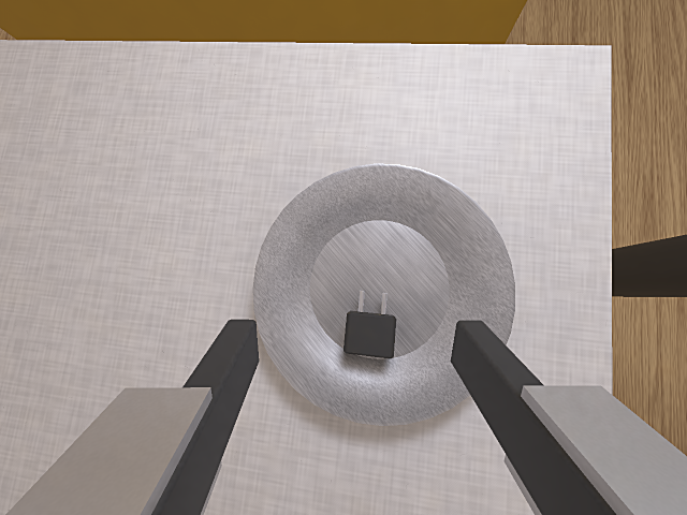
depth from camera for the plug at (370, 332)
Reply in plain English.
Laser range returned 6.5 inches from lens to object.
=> The depth of the plug at (370, 332) is 6.5 inches.
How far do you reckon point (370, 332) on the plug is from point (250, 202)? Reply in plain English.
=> A straight line from point (370, 332) on the plug to point (250, 202) would be 4.8 inches long.
